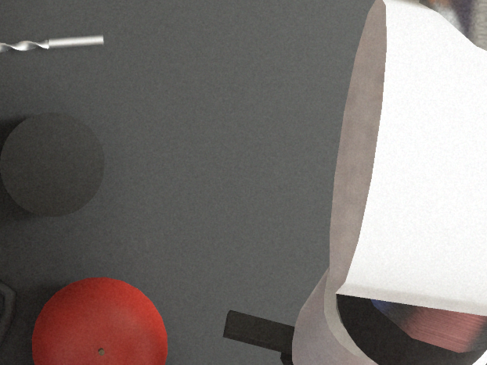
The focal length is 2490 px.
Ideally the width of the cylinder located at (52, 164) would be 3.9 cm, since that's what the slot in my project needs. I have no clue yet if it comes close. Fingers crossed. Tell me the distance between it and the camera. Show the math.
Physical size ≈ 4.6 cm
Edges: (15, 201), (89, 127)
Apparent size = sqrt((89 - 15)^2 + (201 - 127)^2) = 105 px
Distance from the camera = focal length * physical size / apparent size = 2490 * 4.6 / 105 = 109.1 cm
